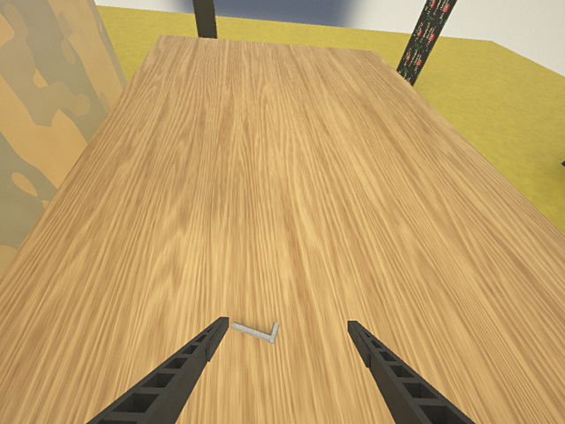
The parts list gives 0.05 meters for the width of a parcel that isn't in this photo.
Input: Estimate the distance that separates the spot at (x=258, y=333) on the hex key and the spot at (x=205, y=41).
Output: Approx. 1.048 meters
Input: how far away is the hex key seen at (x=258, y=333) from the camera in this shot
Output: Approx. 0.272 meters
